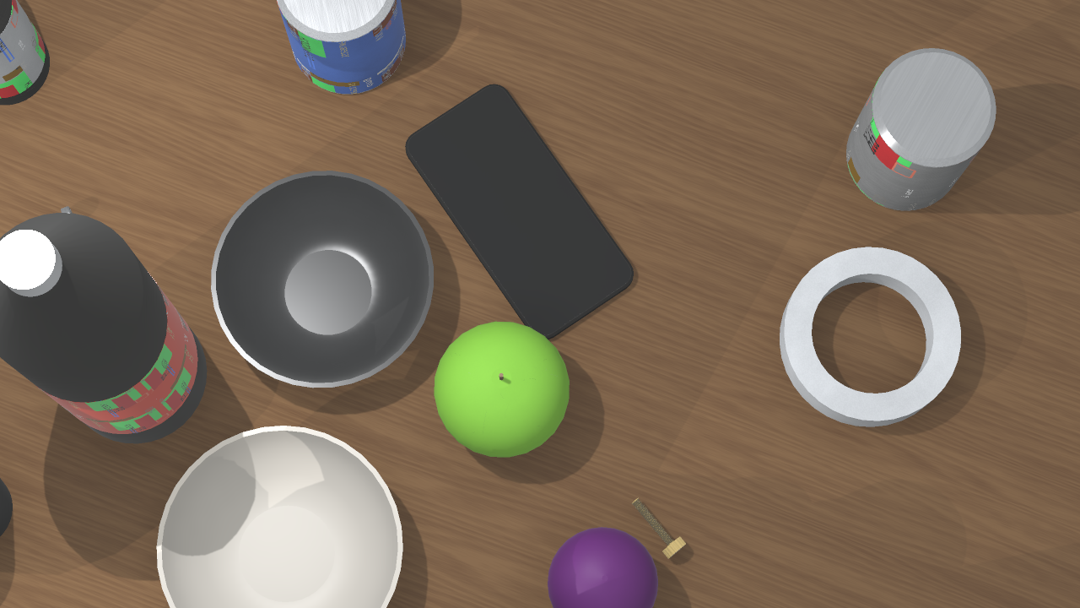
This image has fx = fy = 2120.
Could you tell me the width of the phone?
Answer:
7.7 cm
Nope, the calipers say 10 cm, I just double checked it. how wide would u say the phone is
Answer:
10 cm
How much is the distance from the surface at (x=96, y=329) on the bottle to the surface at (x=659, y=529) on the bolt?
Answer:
51.4 cm
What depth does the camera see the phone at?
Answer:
175 cm
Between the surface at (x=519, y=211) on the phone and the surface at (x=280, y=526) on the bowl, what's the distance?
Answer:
32.3 cm
